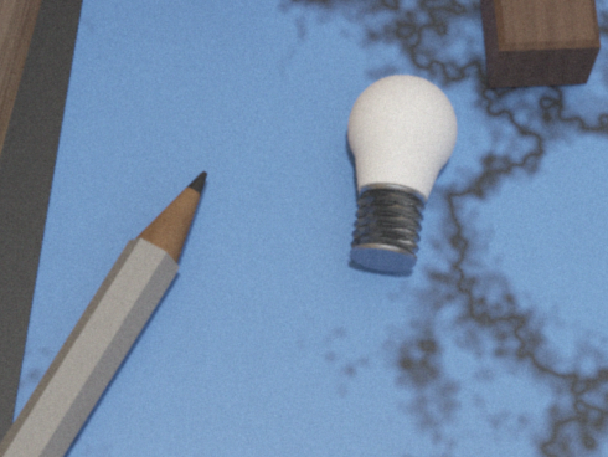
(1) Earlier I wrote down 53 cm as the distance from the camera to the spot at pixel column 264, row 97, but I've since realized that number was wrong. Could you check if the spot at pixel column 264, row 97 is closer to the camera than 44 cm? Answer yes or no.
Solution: yes
